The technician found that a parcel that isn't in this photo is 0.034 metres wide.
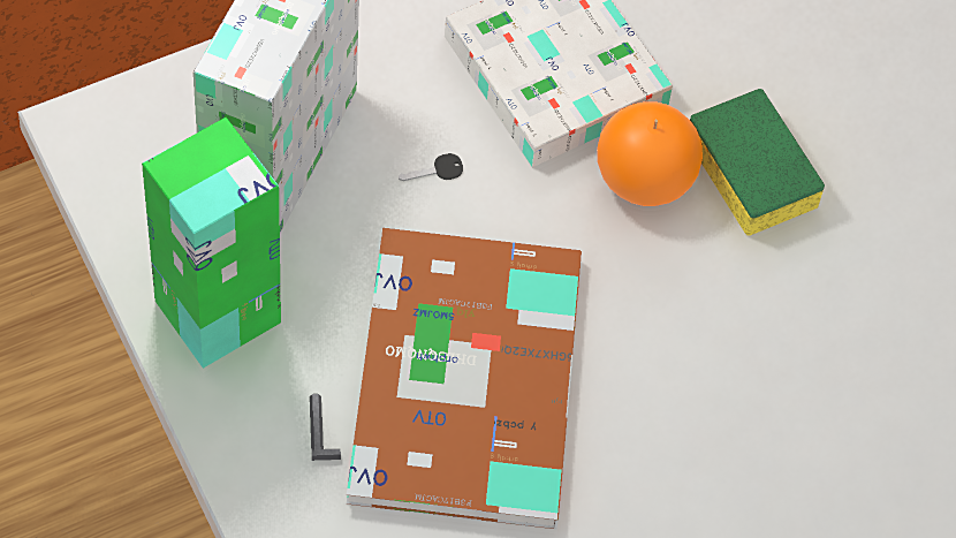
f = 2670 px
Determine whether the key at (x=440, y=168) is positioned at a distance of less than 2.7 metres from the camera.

yes

